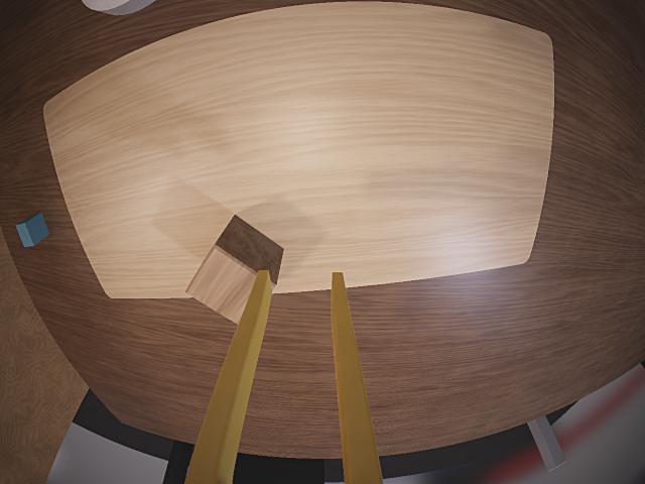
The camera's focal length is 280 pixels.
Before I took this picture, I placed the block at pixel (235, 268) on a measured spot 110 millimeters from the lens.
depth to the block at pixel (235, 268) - 110 millimeters
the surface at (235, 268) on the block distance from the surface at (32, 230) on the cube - 174 millimeters
